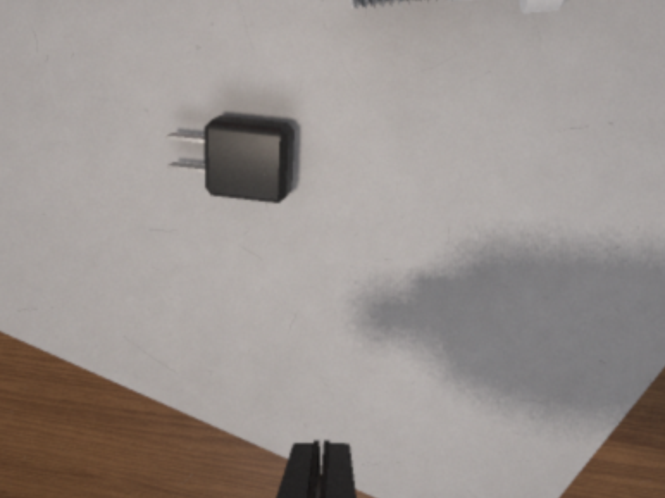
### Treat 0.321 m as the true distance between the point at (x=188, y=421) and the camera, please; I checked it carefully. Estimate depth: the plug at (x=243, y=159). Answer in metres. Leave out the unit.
0.243

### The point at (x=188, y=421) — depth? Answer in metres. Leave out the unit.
0.321

